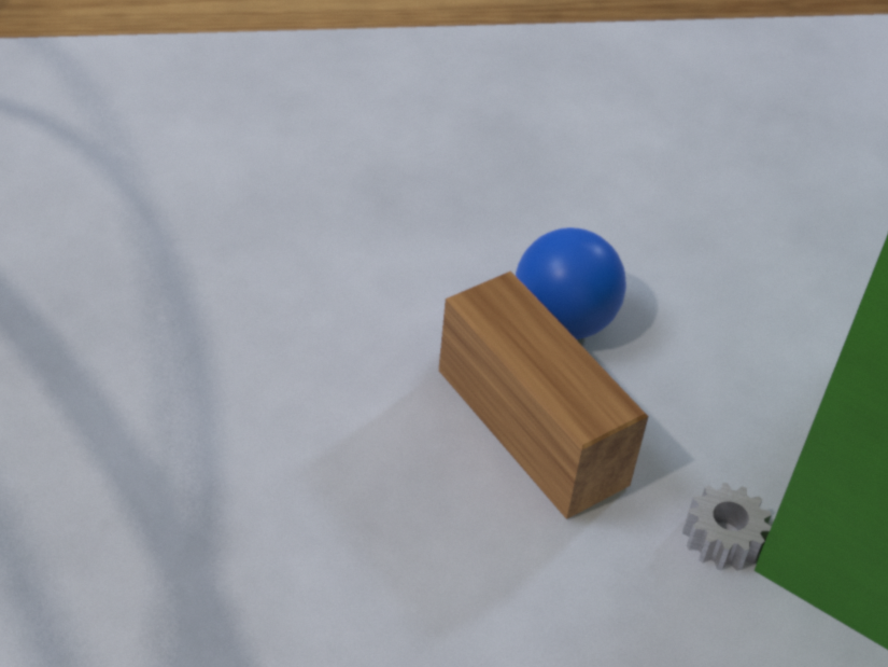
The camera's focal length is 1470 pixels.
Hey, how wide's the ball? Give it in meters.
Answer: Around 0.038 m
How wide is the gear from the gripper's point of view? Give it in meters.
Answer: Around 0.026 m
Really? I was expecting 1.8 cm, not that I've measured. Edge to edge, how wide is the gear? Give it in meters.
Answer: Around 0.026 m
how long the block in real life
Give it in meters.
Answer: Around 0.085 m
